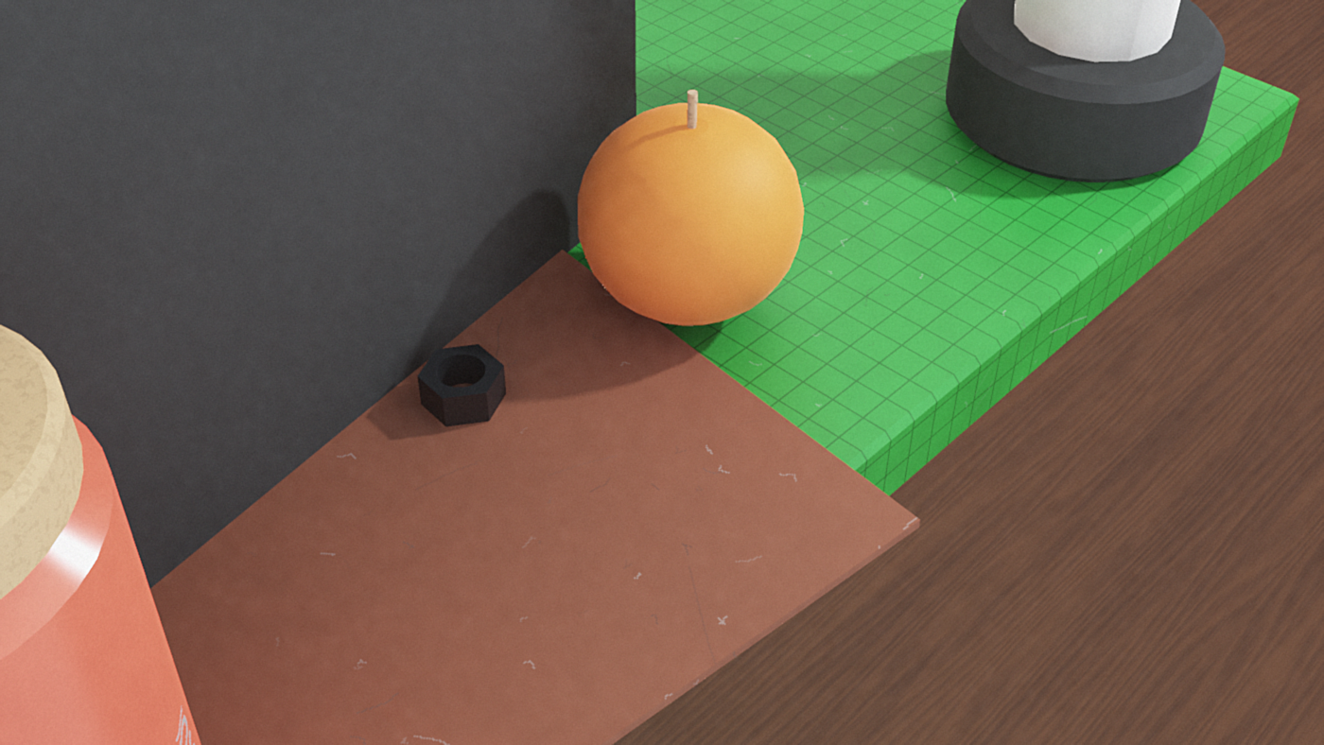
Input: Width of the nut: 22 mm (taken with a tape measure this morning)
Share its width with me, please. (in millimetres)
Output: 22 mm
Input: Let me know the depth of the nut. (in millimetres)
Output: Approx. 409 mm
